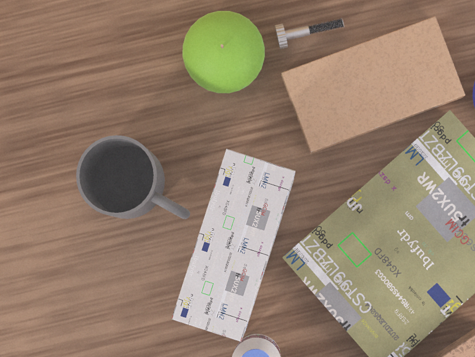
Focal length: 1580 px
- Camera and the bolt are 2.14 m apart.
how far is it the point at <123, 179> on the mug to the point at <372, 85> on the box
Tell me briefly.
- Straight line: 0.36 m.
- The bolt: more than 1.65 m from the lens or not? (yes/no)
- yes
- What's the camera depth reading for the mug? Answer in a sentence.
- The camera is 2.14 m from the mug.
